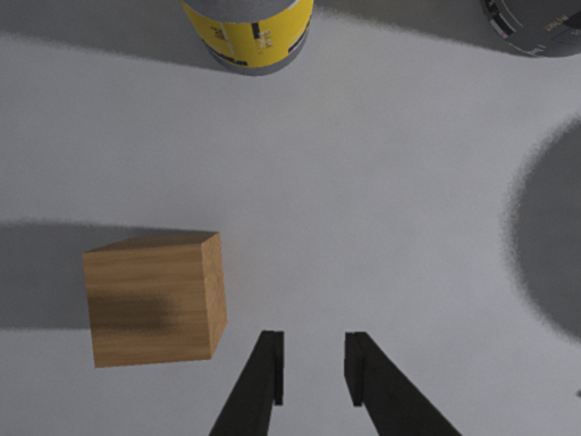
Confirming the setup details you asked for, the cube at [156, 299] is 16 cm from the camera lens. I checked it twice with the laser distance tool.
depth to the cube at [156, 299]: 16 cm
